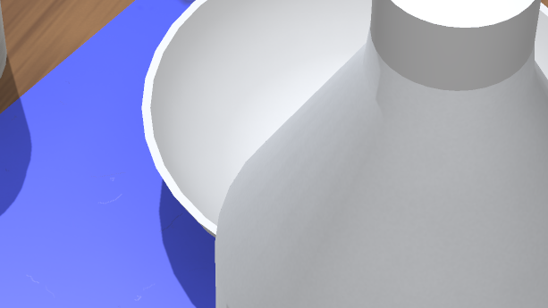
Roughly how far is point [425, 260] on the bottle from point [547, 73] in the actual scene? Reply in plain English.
approx 0.37 meters
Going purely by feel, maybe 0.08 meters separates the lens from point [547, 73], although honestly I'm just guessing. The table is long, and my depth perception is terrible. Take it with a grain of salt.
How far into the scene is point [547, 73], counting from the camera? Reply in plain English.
Depth: 0.73 meters.
